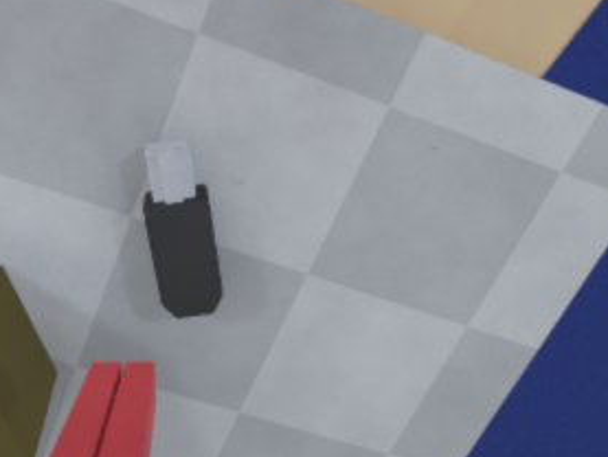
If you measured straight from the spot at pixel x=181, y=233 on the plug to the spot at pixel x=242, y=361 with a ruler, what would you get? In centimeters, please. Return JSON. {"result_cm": 5.8}
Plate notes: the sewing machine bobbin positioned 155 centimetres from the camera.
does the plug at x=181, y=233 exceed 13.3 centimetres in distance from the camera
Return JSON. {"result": true}
